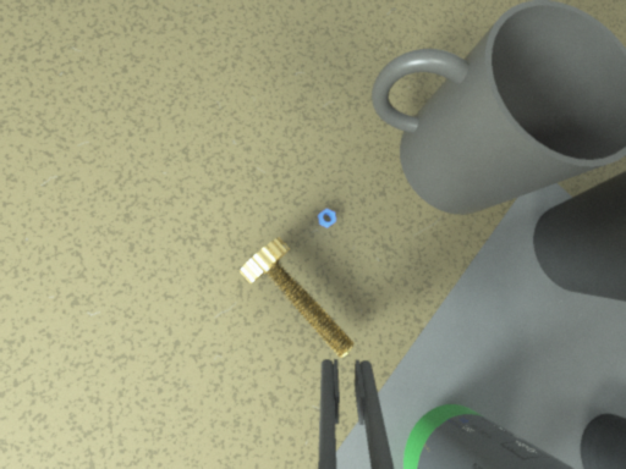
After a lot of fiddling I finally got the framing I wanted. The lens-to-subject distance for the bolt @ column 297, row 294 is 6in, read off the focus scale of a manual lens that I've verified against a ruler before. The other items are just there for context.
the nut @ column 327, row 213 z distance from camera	7in
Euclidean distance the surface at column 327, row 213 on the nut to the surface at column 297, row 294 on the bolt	2.1in
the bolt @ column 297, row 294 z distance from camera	6in
